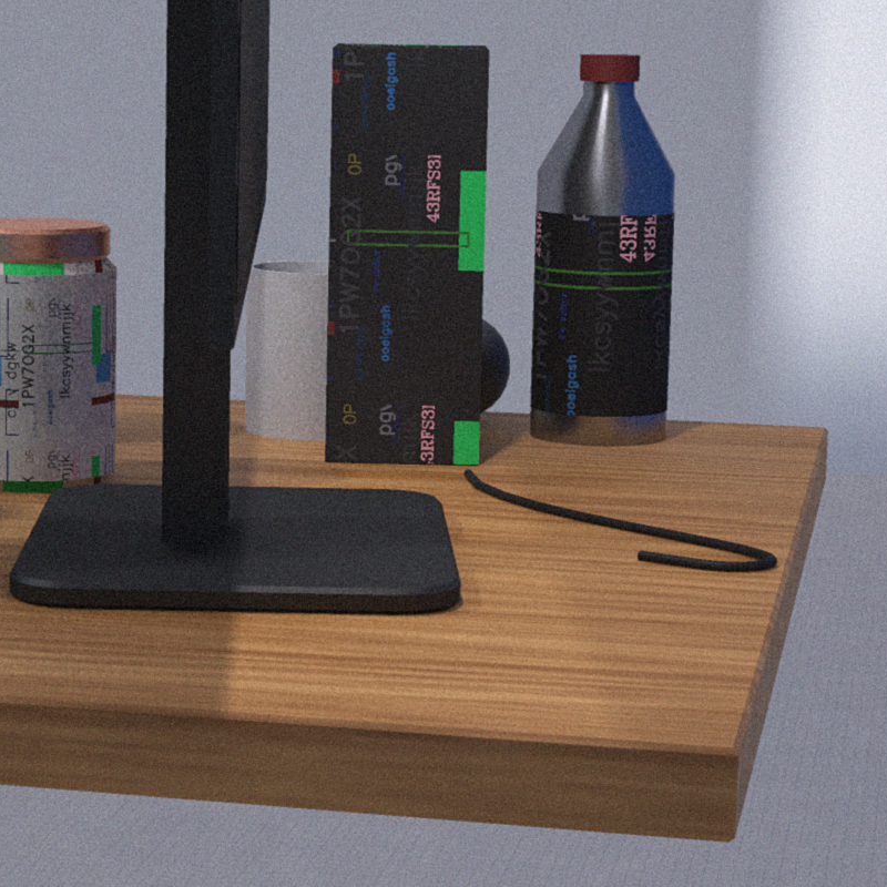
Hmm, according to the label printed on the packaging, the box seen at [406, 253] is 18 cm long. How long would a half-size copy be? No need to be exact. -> 9 cm
